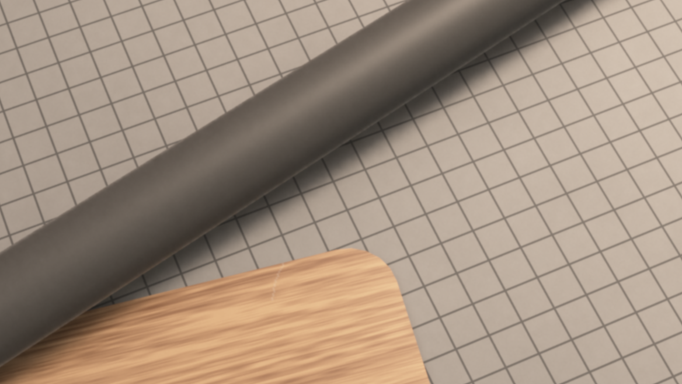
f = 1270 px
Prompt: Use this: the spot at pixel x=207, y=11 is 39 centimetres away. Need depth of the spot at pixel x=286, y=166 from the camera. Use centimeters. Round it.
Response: 34

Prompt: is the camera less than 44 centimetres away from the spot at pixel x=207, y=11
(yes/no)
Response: yes

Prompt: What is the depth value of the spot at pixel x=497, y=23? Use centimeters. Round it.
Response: 36

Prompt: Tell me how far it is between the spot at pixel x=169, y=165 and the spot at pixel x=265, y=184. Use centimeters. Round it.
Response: 3

